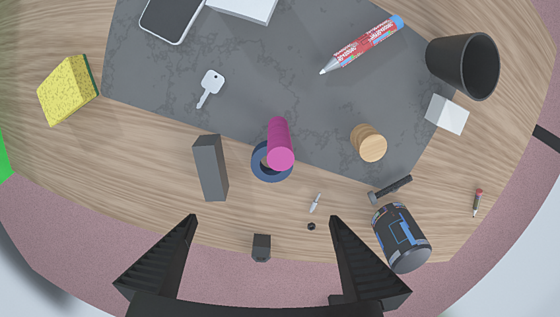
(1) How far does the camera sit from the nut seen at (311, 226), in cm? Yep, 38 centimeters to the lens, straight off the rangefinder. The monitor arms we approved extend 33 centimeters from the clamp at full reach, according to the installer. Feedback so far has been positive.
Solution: 38
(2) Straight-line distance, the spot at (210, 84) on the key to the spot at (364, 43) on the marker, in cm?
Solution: 19
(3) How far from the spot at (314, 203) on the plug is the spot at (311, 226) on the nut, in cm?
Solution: 6
